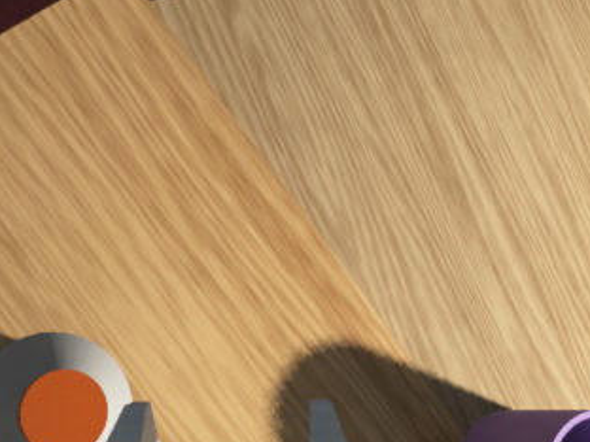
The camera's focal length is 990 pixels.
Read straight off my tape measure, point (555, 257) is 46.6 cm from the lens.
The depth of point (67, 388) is 27.8 cm.
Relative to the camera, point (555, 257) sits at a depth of 46.6 cm.
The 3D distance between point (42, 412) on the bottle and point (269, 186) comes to 17.3 cm.
